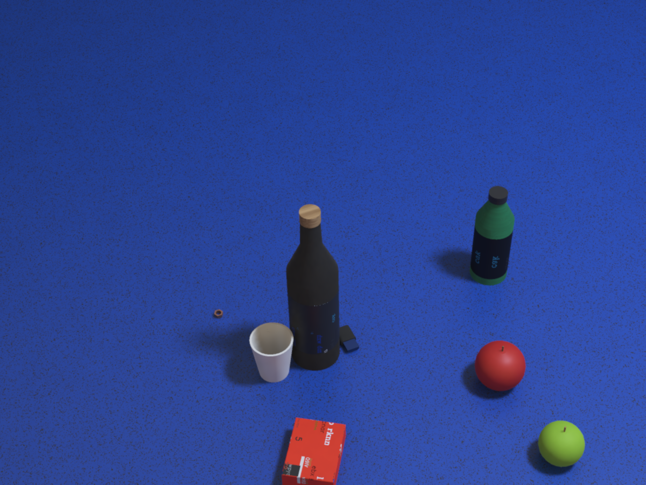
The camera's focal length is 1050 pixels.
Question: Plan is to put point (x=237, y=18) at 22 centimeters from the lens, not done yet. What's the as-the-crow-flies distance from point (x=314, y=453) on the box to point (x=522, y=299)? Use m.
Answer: Measured in 3D, the distance from point (x=314, y=453) on the box to point (x=522, y=299) is 0.46m.

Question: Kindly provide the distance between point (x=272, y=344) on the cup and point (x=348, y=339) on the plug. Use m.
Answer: Measured in 3D, the distance from point (x=272, y=344) on the cup to point (x=348, y=339) on the plug is 0.12m.

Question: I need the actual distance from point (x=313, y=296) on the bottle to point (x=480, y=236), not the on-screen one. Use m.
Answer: The direct distance between point (x=313, y=296) on the bottle and point (x=480, y=236) works out to 0.33m.

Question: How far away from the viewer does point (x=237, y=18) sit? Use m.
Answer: The camera is separated from point (x=237, y=18) by 2.33m.

